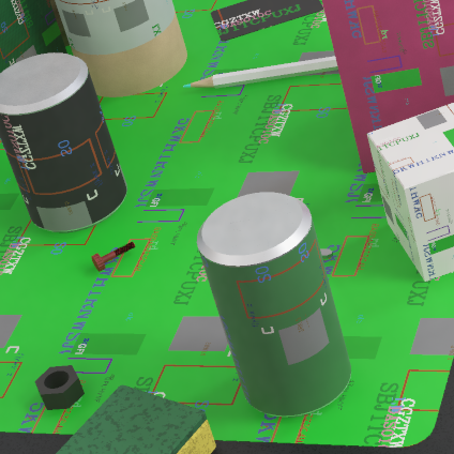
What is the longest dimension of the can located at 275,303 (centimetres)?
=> 13.2
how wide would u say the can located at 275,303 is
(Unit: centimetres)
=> 6.4
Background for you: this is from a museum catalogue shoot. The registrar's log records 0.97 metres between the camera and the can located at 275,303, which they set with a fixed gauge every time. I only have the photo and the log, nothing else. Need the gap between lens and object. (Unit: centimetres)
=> 97
